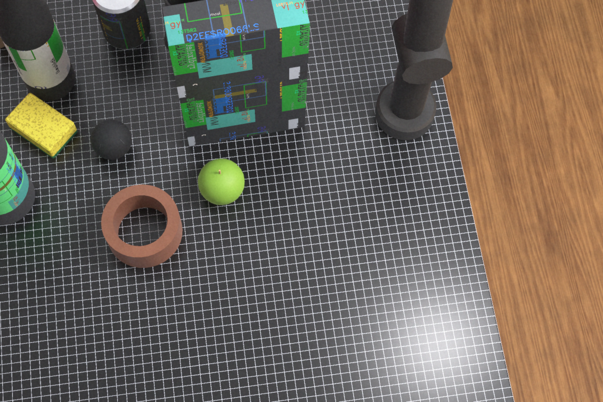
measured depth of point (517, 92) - 249 cm
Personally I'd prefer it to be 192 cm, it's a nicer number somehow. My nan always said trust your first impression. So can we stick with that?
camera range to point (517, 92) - 249 cm
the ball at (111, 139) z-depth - 140 cm
